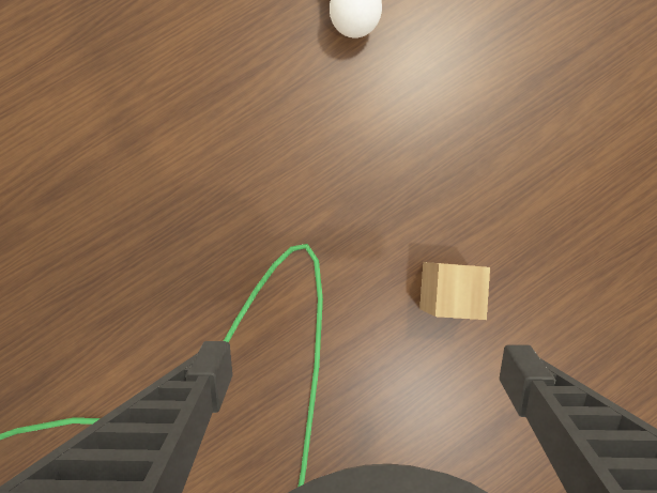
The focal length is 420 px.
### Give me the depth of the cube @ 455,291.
23.7 centimeters

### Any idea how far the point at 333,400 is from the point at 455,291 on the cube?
10 centimeters

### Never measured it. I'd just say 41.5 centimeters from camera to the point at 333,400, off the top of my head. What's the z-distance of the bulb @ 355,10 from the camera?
23.5 centimeters

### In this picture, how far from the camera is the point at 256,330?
25.8 centimeters

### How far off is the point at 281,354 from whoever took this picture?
25.9 centimeters

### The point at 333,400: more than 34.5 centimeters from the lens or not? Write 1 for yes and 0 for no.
0

